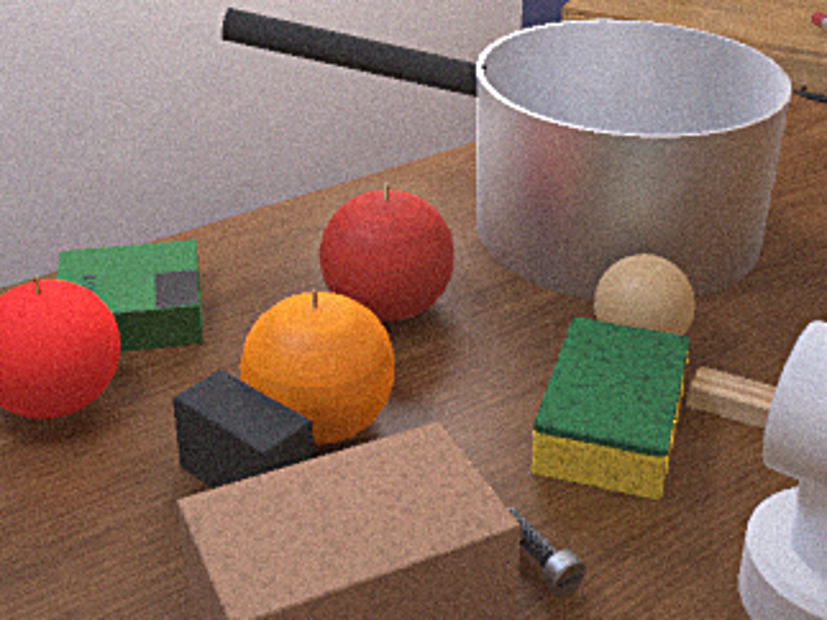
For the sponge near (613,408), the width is 6.5 centimetres.
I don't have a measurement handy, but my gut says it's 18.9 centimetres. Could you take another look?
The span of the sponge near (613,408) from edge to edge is 6.5 centimetres.
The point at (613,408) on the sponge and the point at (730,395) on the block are 7.9 centimetres apart.
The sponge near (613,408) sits 59.2 centimetres from the camera.
